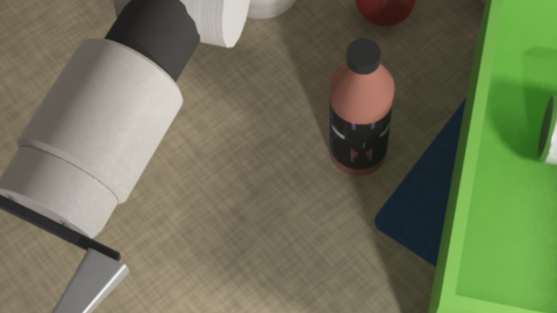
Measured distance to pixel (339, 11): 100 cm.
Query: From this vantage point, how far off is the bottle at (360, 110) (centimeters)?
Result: 78.5
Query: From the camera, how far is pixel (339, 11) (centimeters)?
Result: 100
